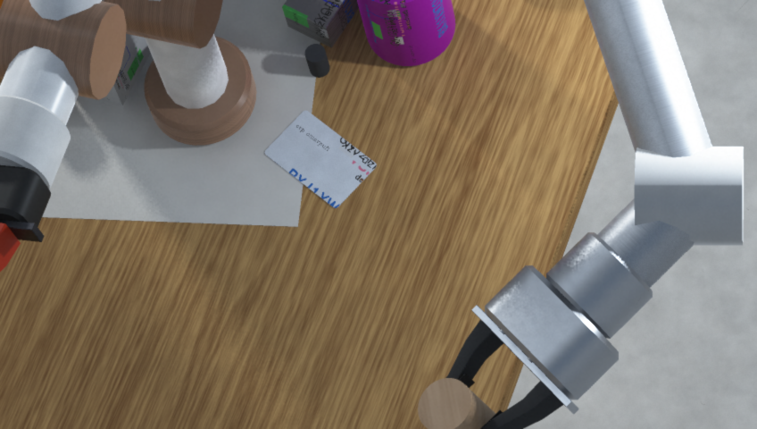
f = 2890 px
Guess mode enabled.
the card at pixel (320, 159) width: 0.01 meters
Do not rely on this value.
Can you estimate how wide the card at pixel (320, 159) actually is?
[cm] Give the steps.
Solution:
Depth ≈ 249.3 cm
Endpoints: (301, 183), (339, 135)
Span in pixels = sqrt((339 - 301)^2 + (183 - 135)^2) = 61 px
True span = depth * span in pixels / focal length = 249.3 * 61 / 2890 = 5.3 cm
